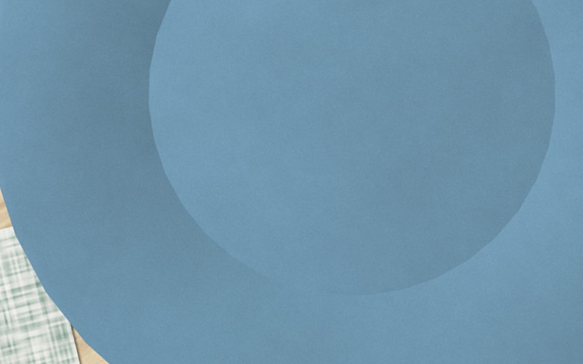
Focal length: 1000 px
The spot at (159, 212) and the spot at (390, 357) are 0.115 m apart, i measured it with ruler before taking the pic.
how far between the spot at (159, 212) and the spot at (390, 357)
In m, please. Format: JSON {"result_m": 0.115}
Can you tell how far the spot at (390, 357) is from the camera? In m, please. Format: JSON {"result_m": 0.419}
